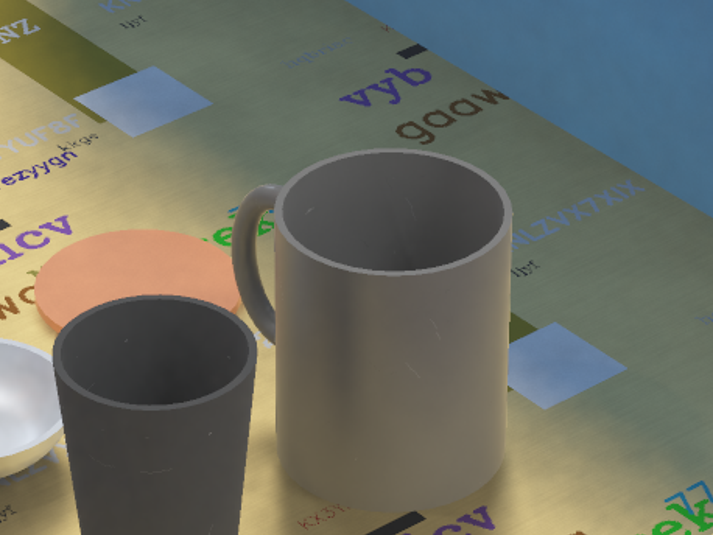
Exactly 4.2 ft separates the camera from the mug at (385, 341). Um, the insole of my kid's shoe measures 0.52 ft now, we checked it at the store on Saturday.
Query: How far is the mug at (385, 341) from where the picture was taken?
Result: 4.2 ft.
